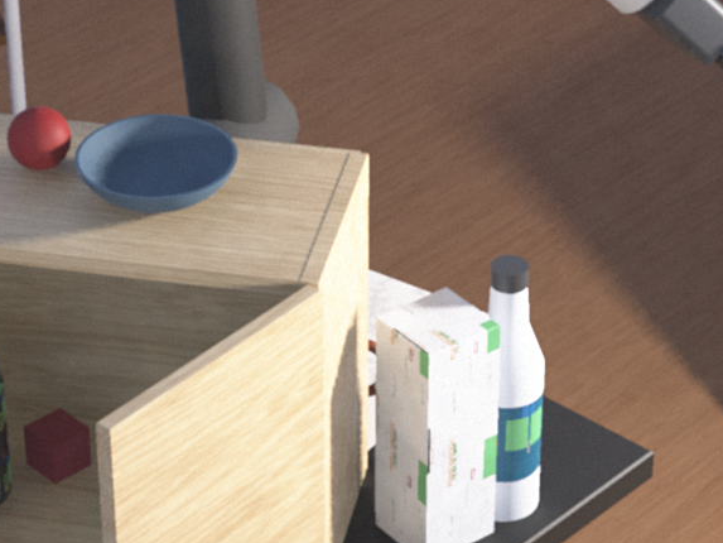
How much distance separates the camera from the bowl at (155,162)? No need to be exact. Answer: I'd estimate 222 cm.
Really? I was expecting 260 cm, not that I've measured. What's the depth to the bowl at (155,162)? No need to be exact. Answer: I'd say 222 cm.
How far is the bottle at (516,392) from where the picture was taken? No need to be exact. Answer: Somewhere near 227 cm.
